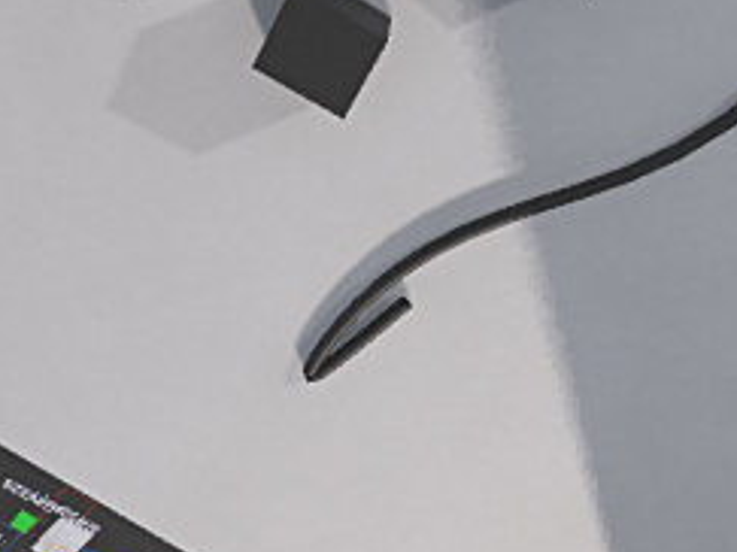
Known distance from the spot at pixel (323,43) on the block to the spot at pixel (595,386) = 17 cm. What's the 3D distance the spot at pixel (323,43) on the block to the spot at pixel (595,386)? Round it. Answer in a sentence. The vector from the spot at pixel (323,43) on the block to the spot at pixel (595,386) has a length of 17 cm.
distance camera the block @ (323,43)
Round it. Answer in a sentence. The distance between the lens and the block @ (323,43) is 29 cm.
